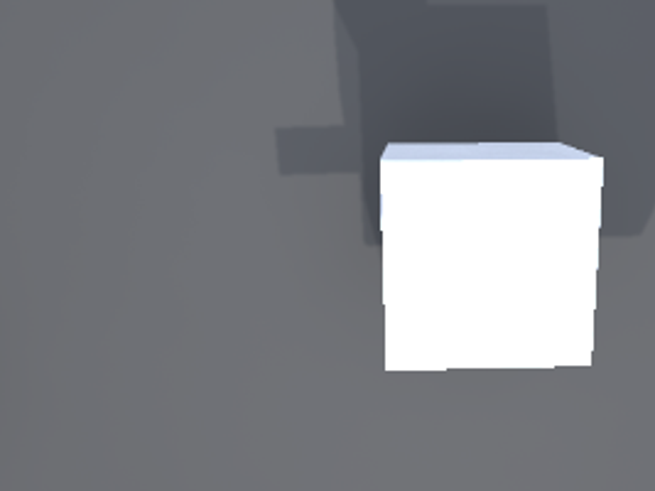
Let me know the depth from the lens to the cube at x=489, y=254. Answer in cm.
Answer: 14.1
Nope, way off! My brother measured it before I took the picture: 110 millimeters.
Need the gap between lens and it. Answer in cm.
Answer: 11
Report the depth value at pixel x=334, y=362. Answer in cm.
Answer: 15.6
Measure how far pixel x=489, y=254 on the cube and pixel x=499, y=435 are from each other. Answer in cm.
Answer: 6.5
